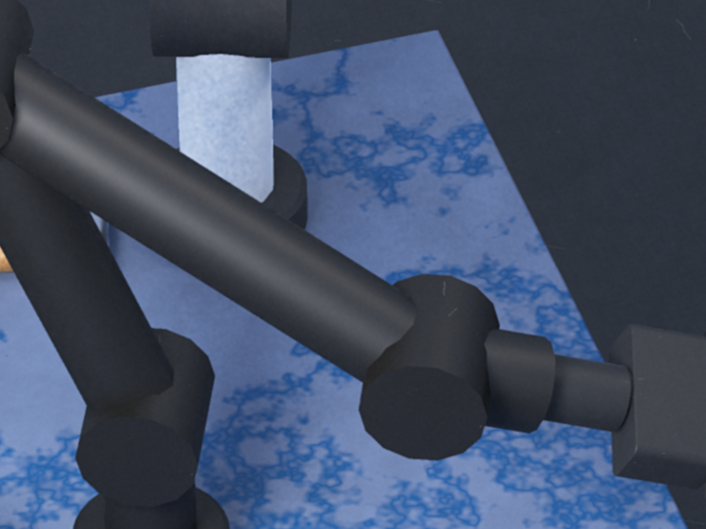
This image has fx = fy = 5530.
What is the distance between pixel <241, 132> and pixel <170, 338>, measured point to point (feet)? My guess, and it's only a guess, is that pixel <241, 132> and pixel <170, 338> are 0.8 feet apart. My estimate is 1 foot.
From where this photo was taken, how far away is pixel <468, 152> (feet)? That's 12.8 feet.
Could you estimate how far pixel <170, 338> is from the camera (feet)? Around 11.5 feet.
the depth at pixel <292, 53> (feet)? About 16.7 feet.
